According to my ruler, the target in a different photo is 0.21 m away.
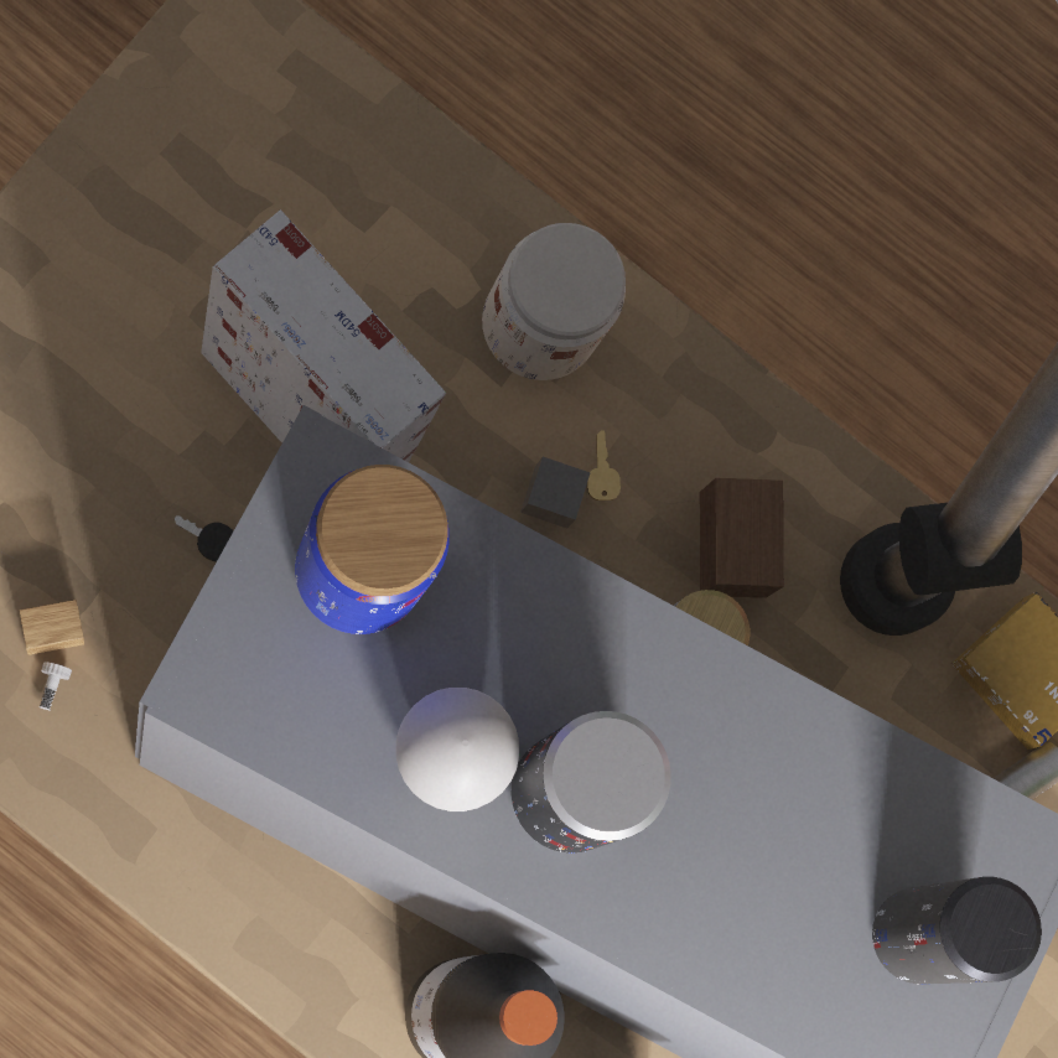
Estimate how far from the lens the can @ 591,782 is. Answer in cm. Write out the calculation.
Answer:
Actual size ≈ 6.3 cm
Opposite edges: (562, 726), (618, 838)
Size in pixels = √((618 − 562)² + (838 − 726)²) = 125 px
Focal length ≈ 2720 px
Distance = focal length × actual size ÷ size in pixels = 2720 × 6.3 ÷ 125 = 137.1 cm
